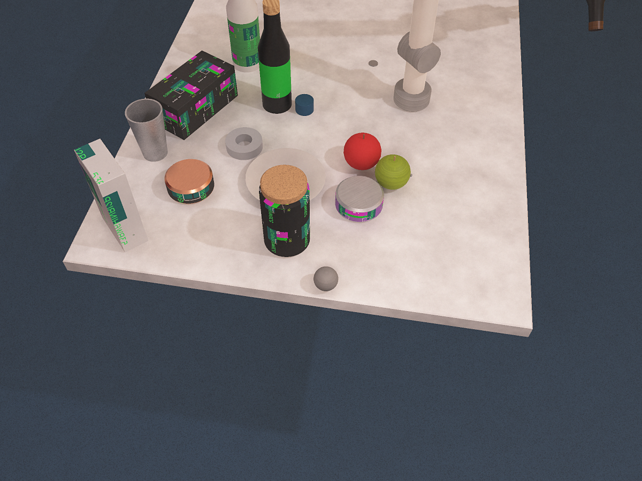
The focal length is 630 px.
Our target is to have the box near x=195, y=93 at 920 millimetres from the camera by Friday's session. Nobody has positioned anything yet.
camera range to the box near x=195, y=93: 1201 millimetres
